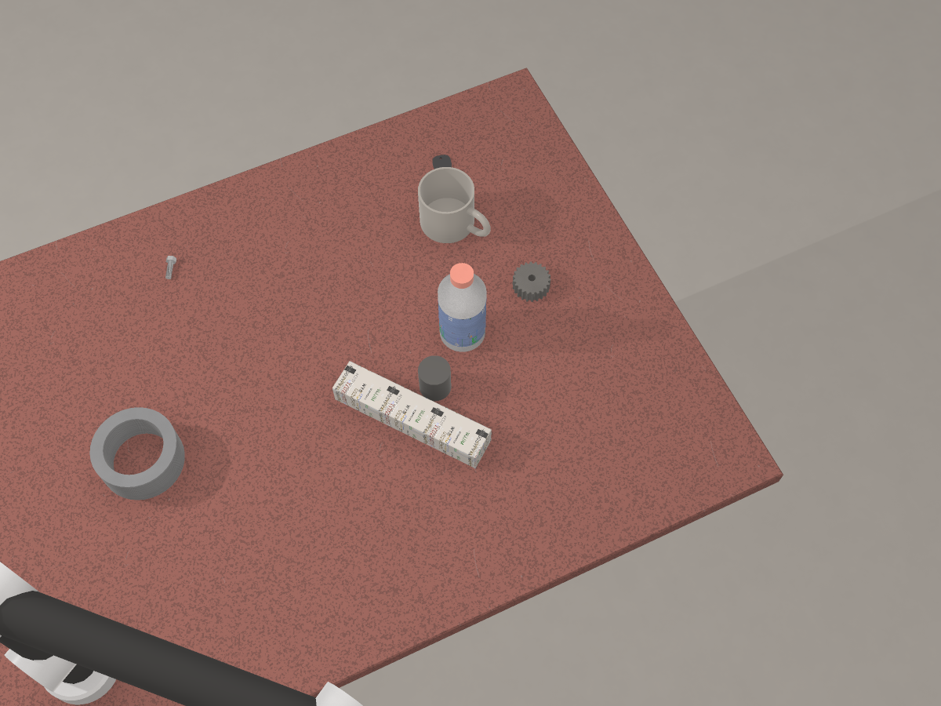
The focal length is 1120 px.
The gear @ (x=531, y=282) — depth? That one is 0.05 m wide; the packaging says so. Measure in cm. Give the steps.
True size = 5.0 cm, as given
Edge pixels: (513, 282), (550, 282)
Size in pixels = 550 - 513 = 37 px
Distance = focal length · true size / size in pixels = 1120 · 5.0 / 37 = 151.4 cm
